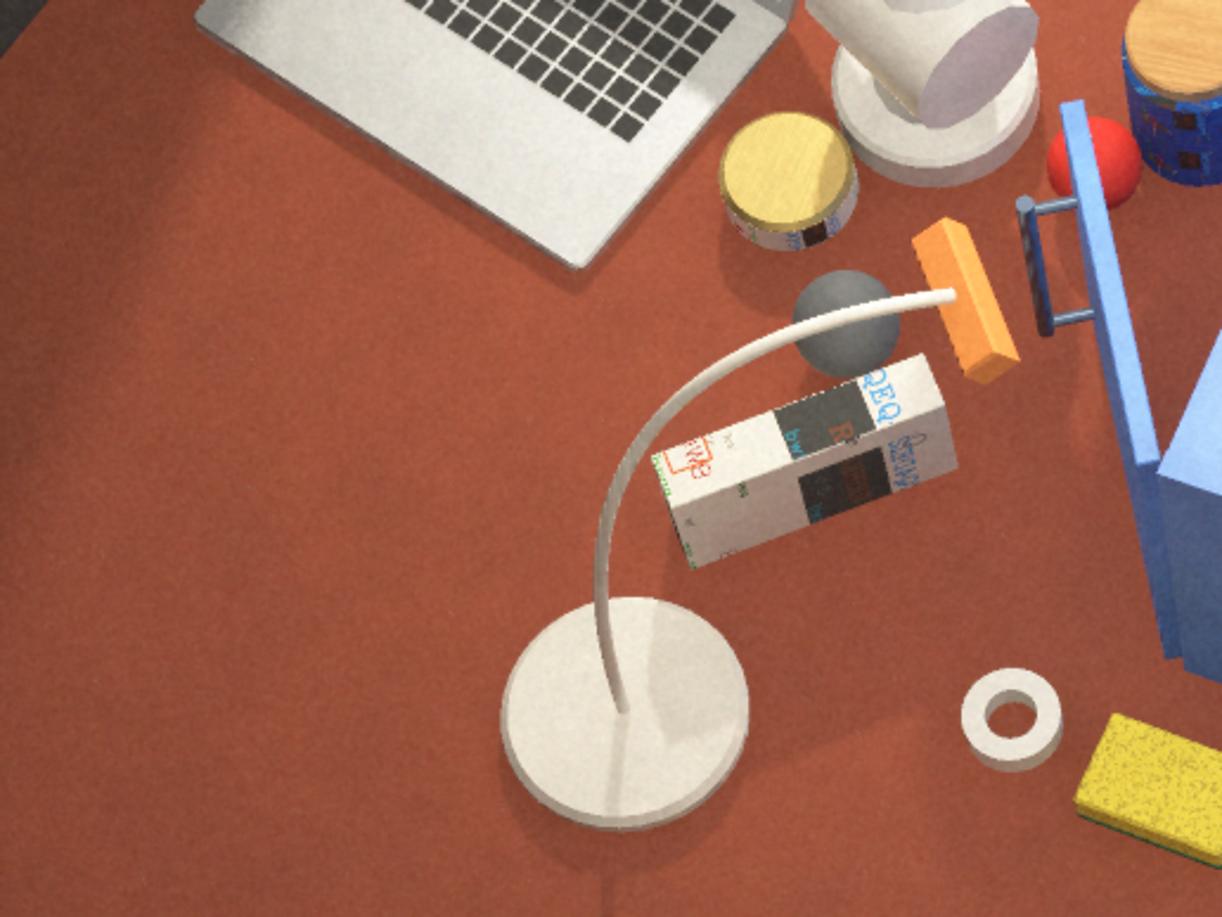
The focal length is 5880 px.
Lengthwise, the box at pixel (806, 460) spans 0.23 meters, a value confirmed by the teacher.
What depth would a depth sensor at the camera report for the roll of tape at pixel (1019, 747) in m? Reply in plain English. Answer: 4.58 meters.
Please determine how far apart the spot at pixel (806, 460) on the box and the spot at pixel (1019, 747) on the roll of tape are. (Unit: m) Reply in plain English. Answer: Straight line: 0.28 meters.
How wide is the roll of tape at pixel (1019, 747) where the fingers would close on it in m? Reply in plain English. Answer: 0.08 meters
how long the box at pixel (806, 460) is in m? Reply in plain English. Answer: It's 0.23 meters long.
